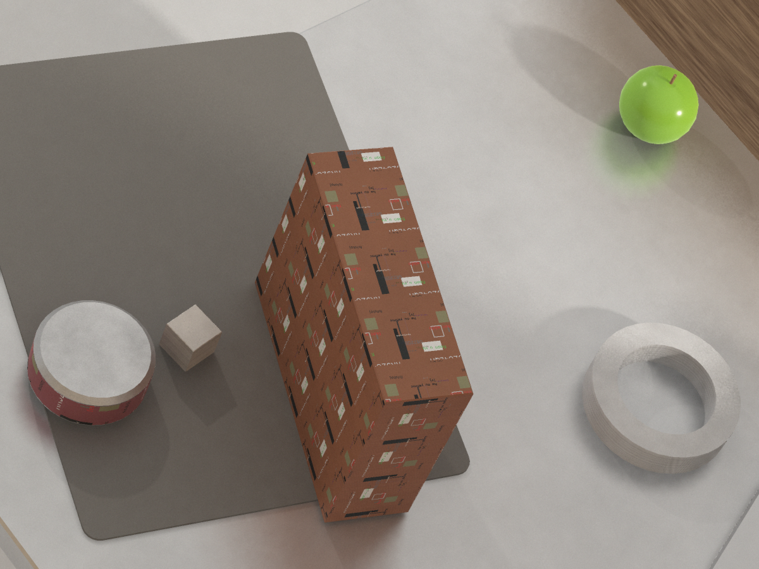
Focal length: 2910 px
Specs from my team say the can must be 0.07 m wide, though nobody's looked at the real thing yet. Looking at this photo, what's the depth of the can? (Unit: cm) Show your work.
Real span ~ 8.4 cm
Endpoints: (32, 345), (150, 380)
Span in the image = sqrt((150 - 32)**2 + (380 - 345)**2) = 123 px
Depth = focal length * real span / span in the image = 2910 * 8.4 / 123 = 198.7 cm
